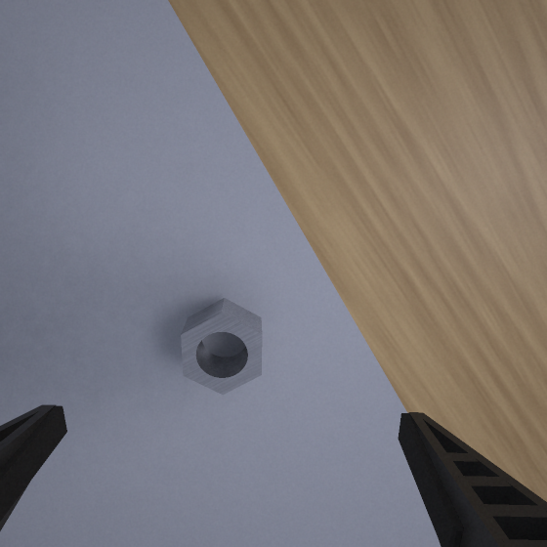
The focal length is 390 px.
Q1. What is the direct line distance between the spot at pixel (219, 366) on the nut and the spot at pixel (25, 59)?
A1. Approximately 109 mm.

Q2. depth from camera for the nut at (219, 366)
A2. Approximately 135 mm.

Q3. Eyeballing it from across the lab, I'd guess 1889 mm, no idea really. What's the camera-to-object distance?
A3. Approximately 135 mm.

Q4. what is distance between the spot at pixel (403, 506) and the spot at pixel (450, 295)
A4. Approximately 95 mm.

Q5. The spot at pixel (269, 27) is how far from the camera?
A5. Approximately 113 mm.

